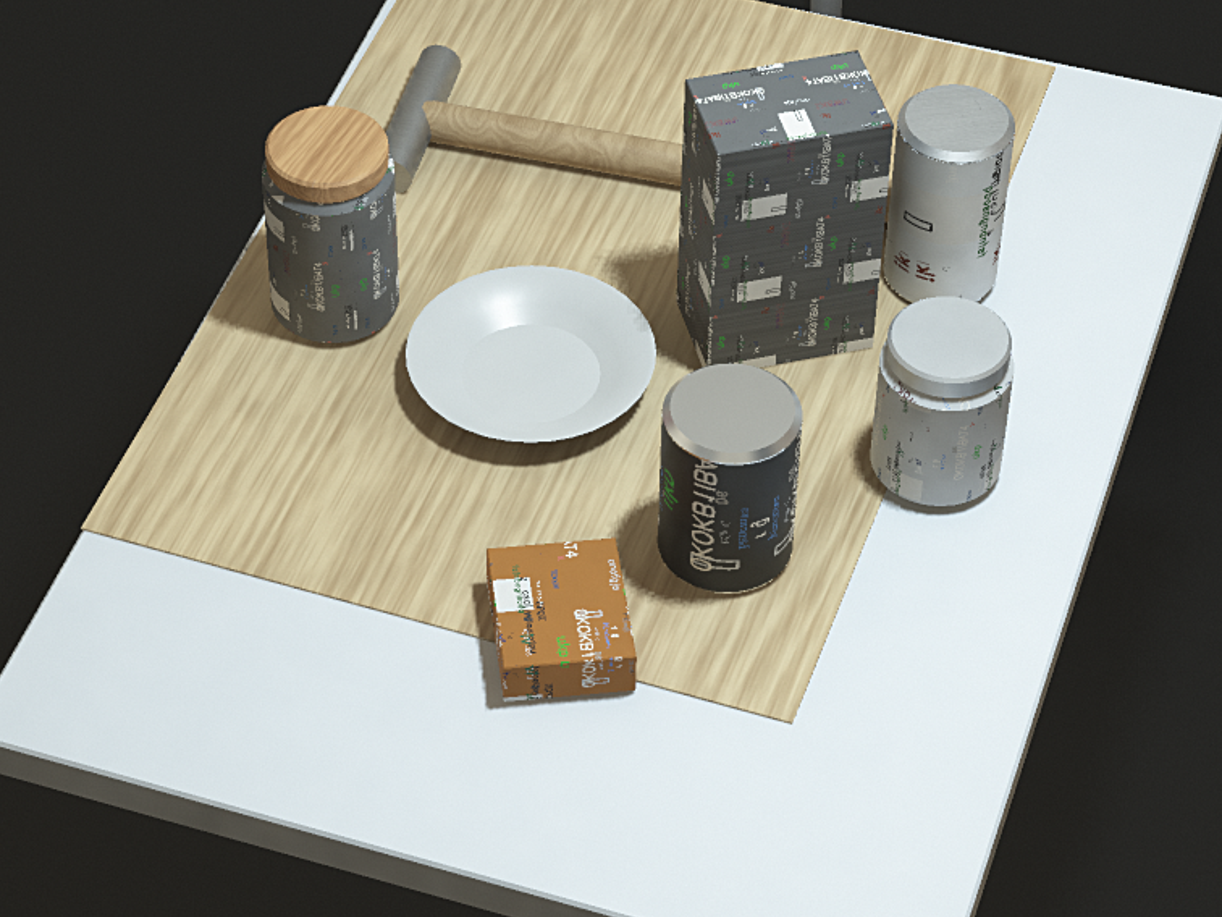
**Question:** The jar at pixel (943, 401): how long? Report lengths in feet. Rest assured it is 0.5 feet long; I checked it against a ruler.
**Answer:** 0.5 feet

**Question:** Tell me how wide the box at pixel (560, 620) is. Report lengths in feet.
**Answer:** 0.3 feet

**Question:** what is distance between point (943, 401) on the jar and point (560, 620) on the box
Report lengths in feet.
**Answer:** 1 foot

